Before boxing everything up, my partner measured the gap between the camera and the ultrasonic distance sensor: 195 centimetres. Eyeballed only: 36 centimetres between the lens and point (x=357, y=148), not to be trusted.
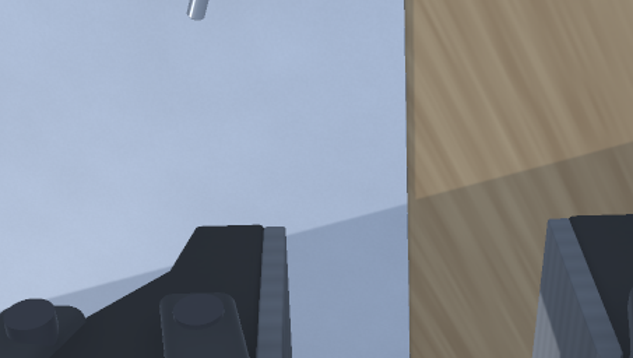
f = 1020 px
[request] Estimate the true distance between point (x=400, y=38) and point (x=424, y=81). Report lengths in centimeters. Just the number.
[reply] 1.3
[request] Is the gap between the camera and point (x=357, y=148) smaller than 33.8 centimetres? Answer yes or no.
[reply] yes
